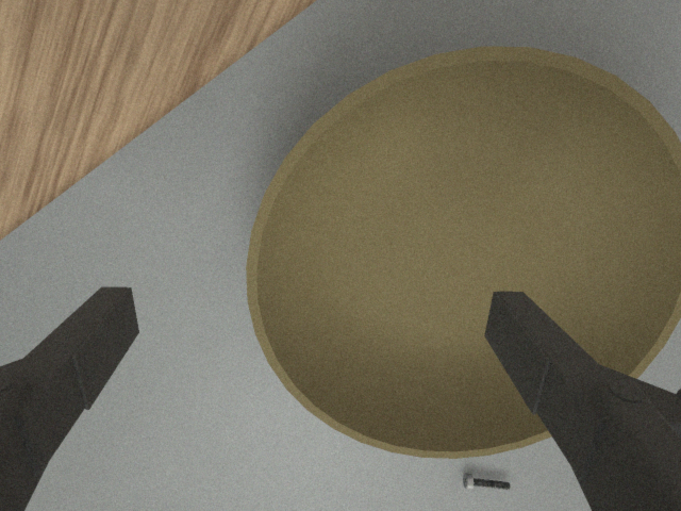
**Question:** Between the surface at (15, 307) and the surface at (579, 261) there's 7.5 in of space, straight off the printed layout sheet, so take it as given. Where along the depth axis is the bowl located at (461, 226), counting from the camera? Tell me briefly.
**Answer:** 5.4 in from the camera.

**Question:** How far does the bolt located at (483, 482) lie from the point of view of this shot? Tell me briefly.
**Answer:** The camera is 7.1 in from the bolt located at (483, 482).

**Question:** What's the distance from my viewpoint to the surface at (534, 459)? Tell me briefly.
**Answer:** Depth: 7.1 in.

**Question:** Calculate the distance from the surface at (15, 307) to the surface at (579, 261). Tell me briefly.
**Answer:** The answer is 7.5 in.

